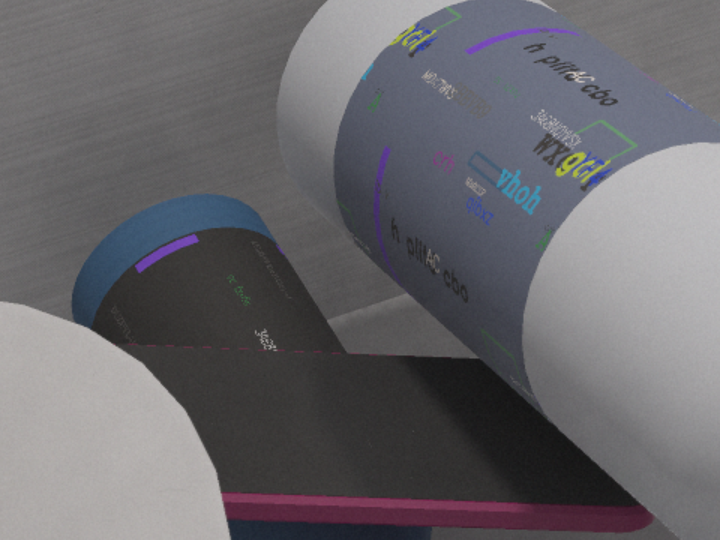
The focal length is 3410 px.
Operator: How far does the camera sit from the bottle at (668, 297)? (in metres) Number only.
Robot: 0.805
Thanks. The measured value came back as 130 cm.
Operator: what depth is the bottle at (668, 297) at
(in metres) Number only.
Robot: 1.3
